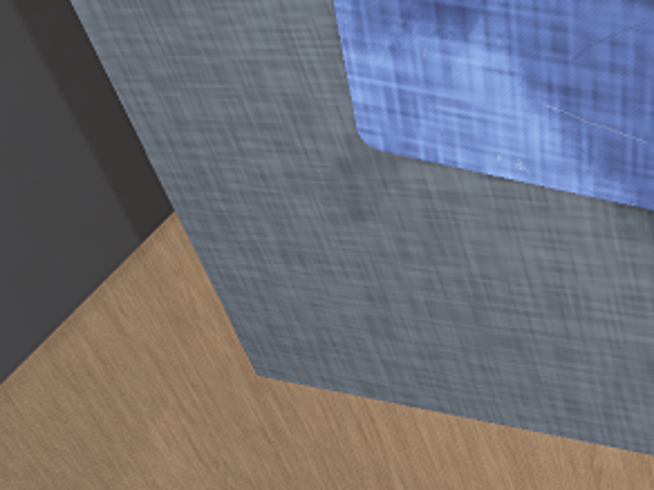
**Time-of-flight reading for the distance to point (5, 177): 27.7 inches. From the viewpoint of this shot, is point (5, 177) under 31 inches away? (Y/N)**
Y

